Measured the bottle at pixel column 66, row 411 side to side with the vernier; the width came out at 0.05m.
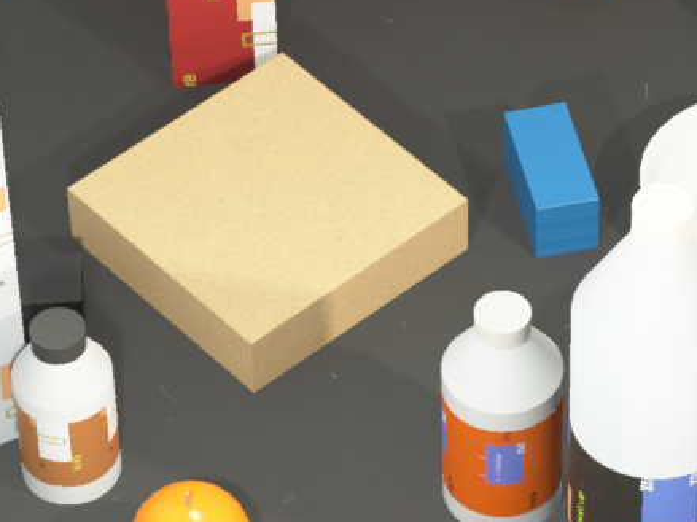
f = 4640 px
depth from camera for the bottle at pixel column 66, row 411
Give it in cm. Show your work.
Actual span ≈ 5.0 cm, as given
Endpoints: (16, 411), (114, 400)
Span in the image = √((114 − 16)² + (411 − 400)²) = 99 px
Depth = focal length × actual span / span in the image = 4640 × 5.0 / 99 = 234.3 cm
